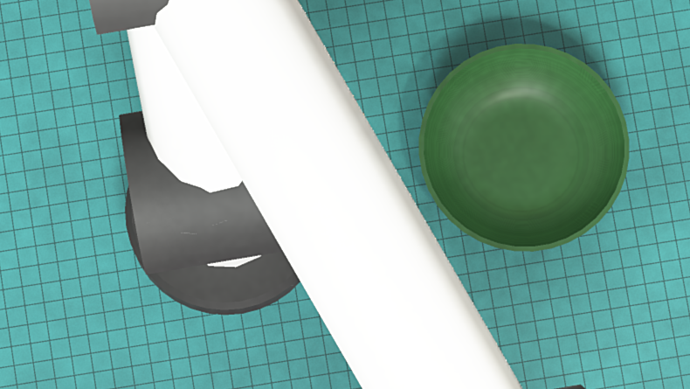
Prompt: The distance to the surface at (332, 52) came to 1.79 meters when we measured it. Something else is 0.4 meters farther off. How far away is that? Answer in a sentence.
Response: It works out to 2.19 meters.

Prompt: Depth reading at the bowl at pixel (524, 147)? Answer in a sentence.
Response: It's 1.78 meters away.

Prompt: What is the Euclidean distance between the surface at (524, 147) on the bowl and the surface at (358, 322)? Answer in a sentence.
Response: It comes to 0.35 meters.

